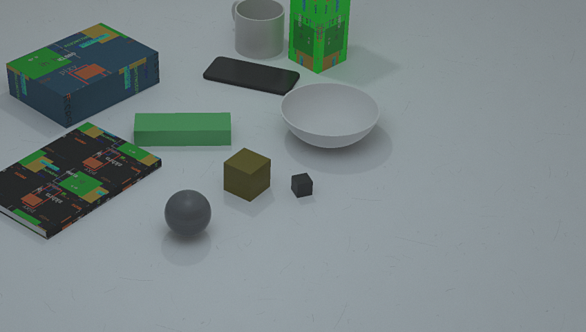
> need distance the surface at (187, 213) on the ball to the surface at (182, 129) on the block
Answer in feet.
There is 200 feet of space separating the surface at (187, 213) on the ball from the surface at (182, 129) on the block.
About 0.8 feet, going by the photo. Is 200 feet a typo?
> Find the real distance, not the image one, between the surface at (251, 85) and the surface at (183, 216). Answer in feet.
Estimated: 1.4 feet.
